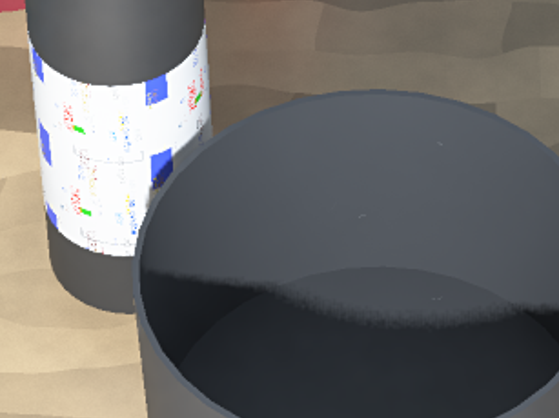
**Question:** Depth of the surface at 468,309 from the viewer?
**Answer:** 2.38 m

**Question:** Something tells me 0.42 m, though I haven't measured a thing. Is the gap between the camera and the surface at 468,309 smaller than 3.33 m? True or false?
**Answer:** true

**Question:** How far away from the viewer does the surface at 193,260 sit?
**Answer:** 2.33 m

